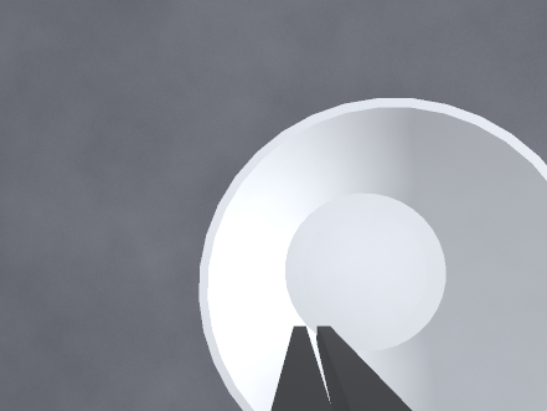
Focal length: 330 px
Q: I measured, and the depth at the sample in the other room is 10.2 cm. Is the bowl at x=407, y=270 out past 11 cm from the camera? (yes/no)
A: Yes
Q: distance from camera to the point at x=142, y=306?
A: Seen from the camera, the point at x=142, y=306 lies at a depth of 14.6 cm.
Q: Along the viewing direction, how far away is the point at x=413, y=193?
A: The distance from the camera to the point at x=413, y=193 is 13.7 cm.
